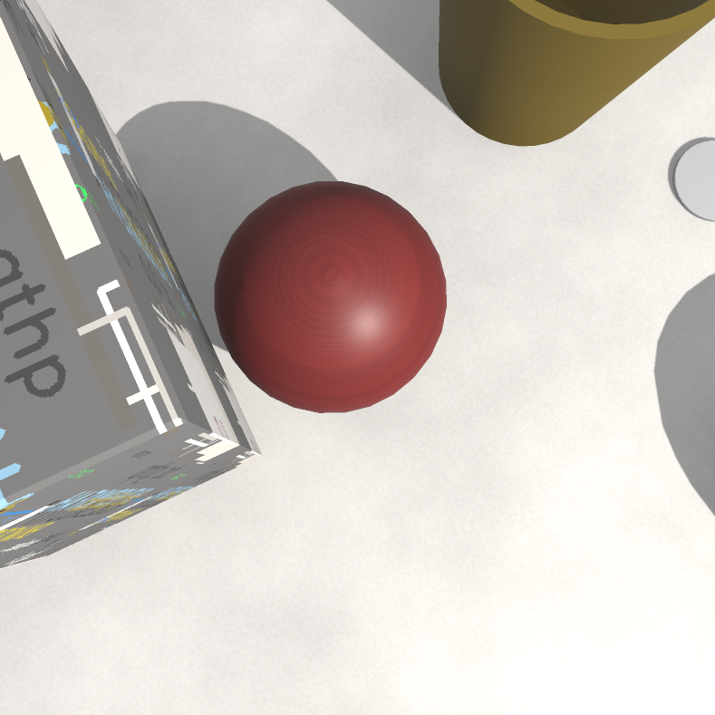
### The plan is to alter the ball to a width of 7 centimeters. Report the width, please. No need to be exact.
approx. 5 centimeters

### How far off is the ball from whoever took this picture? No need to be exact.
approx. 24 centimeters

